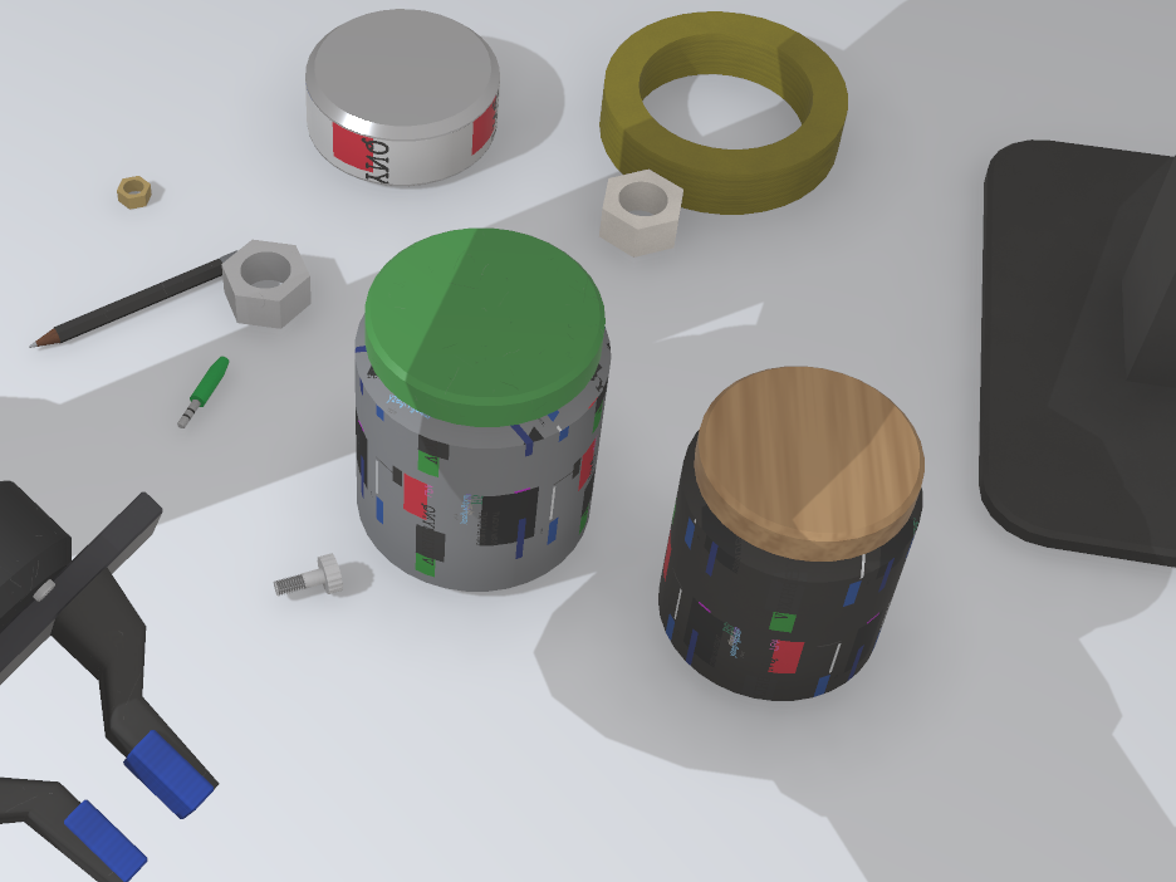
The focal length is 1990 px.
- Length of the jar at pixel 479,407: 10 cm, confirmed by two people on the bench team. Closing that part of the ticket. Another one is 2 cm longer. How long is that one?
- 12 cm
